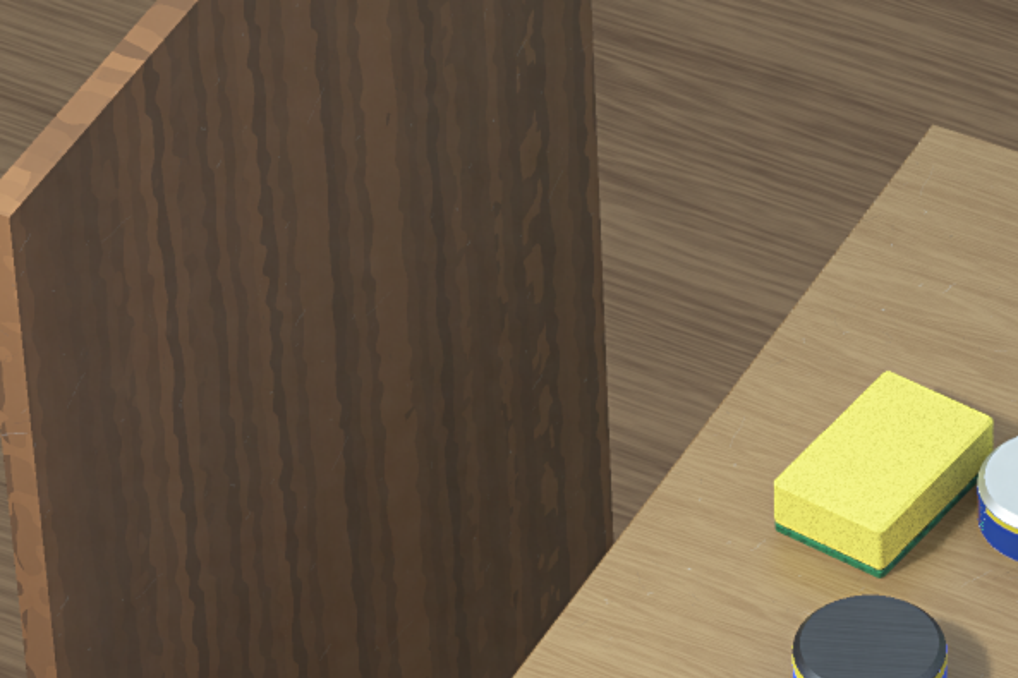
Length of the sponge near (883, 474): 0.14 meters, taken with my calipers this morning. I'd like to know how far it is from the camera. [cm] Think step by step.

Real size = 14.0 cm (given)
Edge pixels: (811, 547), (955, 402)
Size in pixels = sqrt((955 - 811)^2 + (547 - 402)^2) = 204 px
Focal length ≈ 8650 px
Distance from the camera = focal length * real size / size in pixels = 8650 * 14.0 / 204 = 593.6 cm
